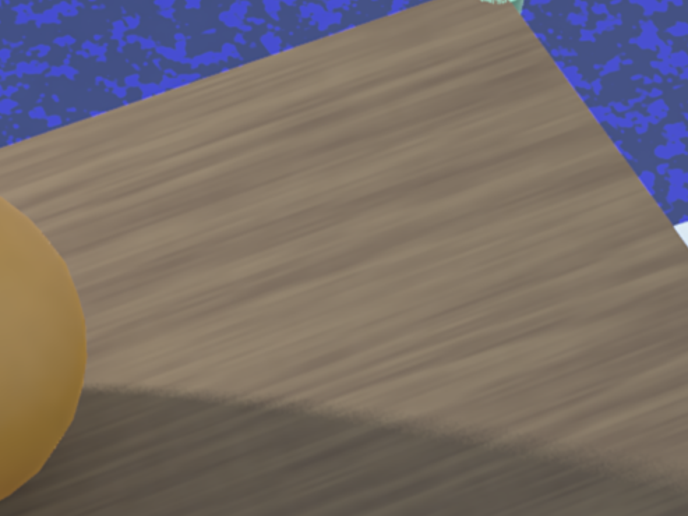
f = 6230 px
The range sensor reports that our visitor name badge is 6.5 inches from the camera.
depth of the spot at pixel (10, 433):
41.1 inches.
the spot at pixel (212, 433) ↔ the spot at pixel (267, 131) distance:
2.8 inches.
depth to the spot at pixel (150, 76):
118.5 inches.
